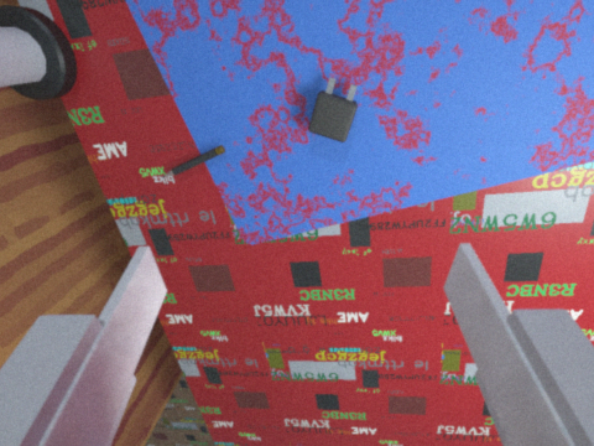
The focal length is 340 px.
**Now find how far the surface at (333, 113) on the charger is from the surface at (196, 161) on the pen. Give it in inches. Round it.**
Straight line: 7 in.

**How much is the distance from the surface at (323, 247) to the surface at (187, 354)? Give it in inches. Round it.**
Estimated: 13 in.

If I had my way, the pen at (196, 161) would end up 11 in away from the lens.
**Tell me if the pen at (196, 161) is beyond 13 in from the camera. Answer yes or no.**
yes

